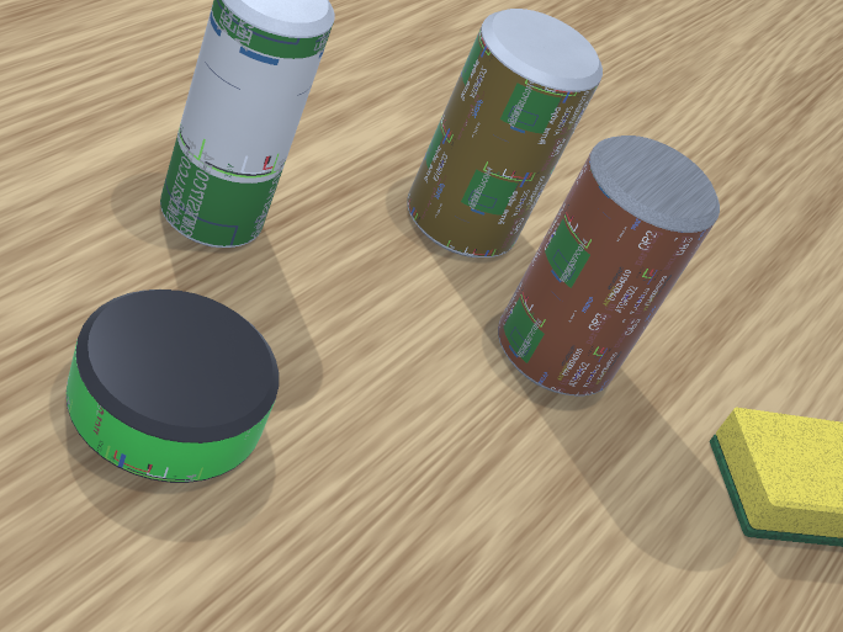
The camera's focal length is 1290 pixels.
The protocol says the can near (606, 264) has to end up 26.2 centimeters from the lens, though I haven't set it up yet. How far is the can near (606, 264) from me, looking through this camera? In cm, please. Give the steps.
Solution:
Actual size ~ 6.3 cm
Endpoints: (547, 234), (664, 299)
Apparent size = sqrt((664 - 547)**2 + (299 - 234)**2) = 134 px
Distance from the camera = focal length * actual size / apparent size = 1290 * 6.3 / 134 = 60.6 cm
